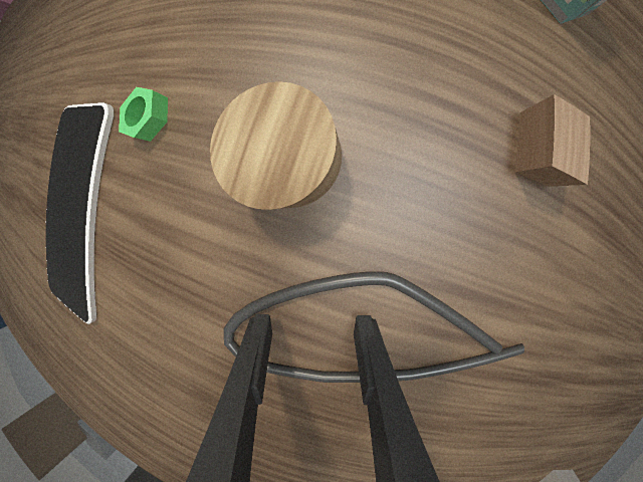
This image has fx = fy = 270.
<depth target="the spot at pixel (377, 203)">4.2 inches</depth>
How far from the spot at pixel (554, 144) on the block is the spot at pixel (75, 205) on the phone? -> about 10 inches
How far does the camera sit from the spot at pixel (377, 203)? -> 4.2 inches
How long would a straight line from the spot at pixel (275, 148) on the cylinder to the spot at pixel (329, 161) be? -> about 0.7 inches
